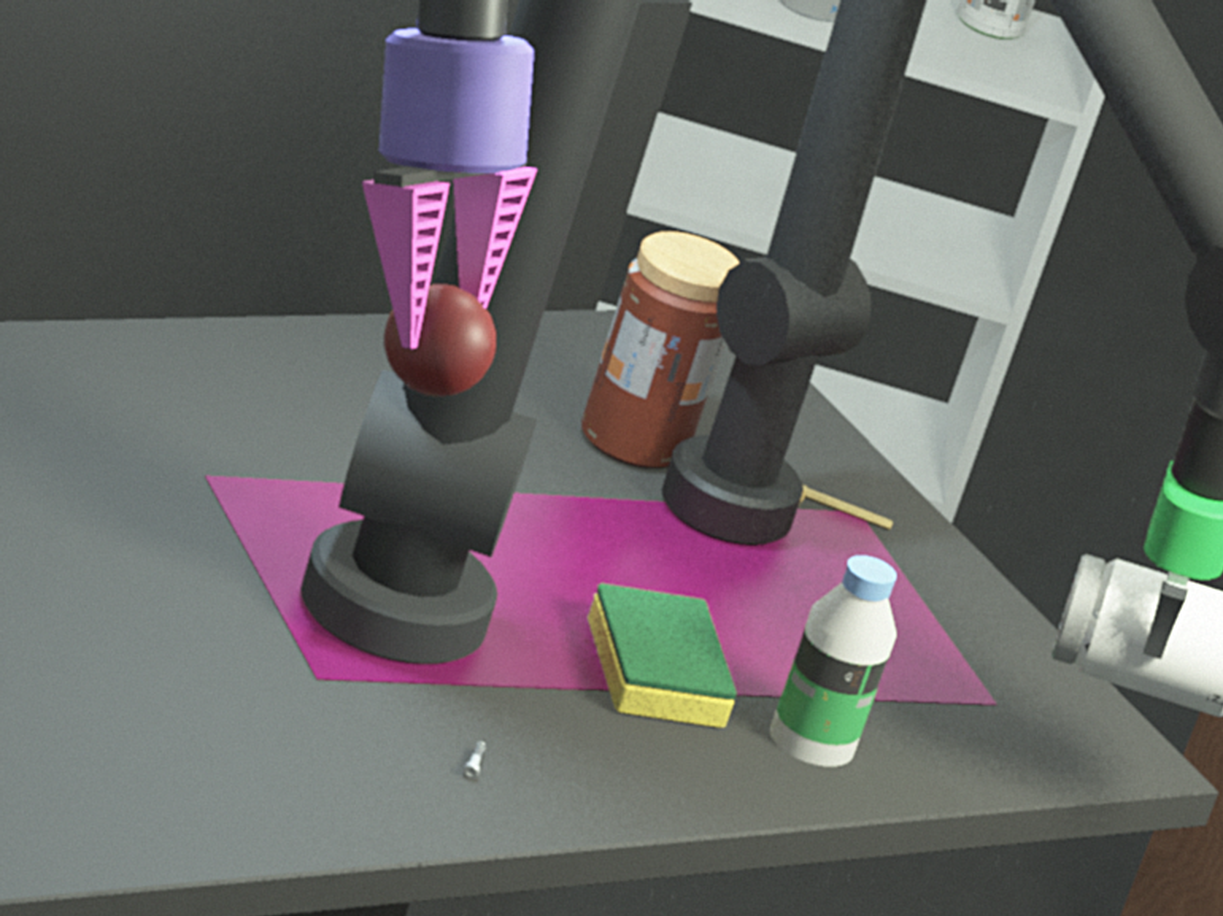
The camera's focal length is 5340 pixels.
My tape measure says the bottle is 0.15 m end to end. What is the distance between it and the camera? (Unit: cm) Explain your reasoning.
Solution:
Physical size = 15.0 cm (from the question)
Edge pixels: (804, 759), (876, 558)
Size in the image = √((876 − 804)² + (759 − 558)²) = 214 px
Distance = focal length × physical size / size in the image = 5340 × 15.0 / 214 = 374.3 cm
